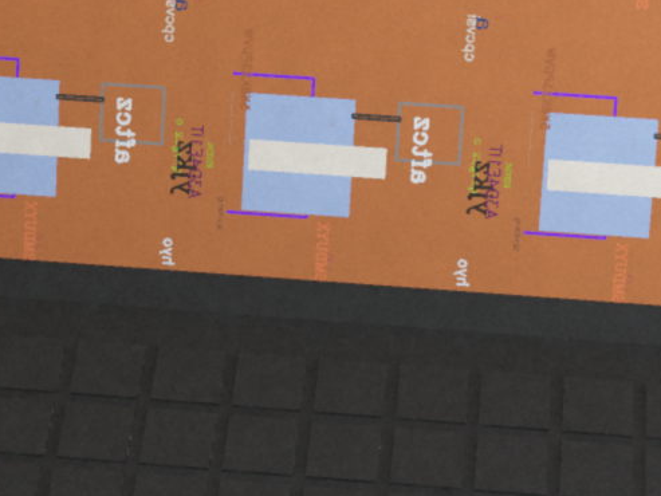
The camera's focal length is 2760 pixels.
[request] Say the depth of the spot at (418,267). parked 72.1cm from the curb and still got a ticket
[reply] 65.2cm
